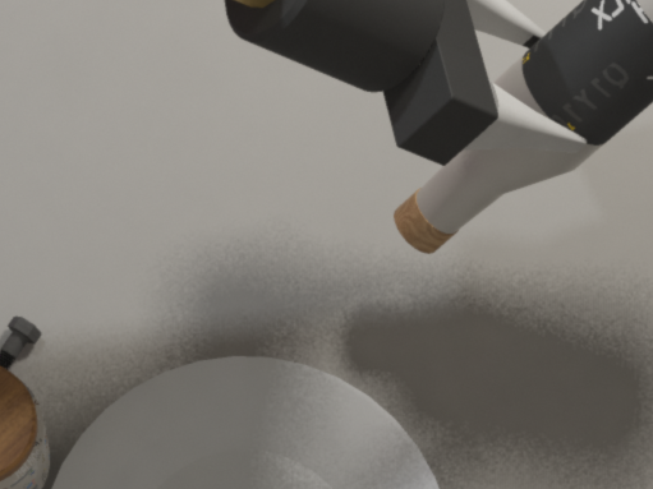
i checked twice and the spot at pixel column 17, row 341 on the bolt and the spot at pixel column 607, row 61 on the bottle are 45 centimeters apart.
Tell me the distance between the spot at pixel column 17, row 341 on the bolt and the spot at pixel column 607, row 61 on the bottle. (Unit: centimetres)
I get 45 cm.
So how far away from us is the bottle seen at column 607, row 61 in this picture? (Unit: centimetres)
It's 200 cm away.
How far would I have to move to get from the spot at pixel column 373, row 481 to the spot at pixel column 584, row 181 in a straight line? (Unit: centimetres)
I get 26 cm.
